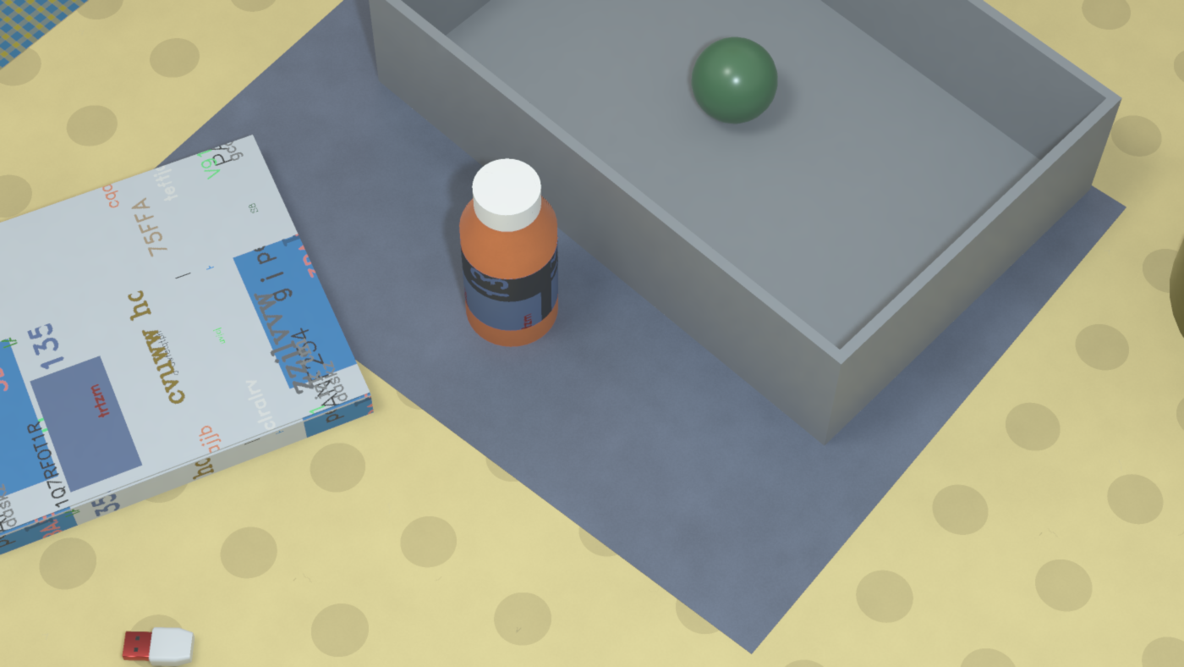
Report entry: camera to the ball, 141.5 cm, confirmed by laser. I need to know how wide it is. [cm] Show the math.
Depth ~ 141.5 cm (given)
Endpoints: (692, 80), (777, 80)
Span in pixels = 777 - 692 = 85 px
Focal length ~ 2230 px
True span = depth * span in pixels / focal length = 141.5 * 85 / 2230 = 5.4 cm
